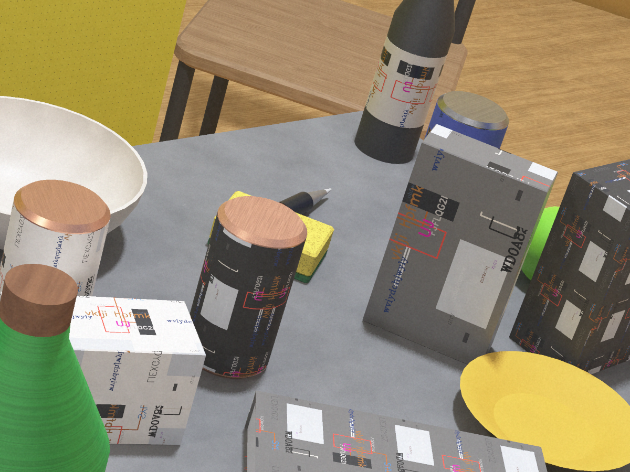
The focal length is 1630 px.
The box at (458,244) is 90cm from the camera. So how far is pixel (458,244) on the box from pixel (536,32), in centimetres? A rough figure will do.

I get 228cm.

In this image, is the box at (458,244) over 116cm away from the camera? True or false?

False.

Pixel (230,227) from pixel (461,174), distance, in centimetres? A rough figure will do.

It comes to 14cm.

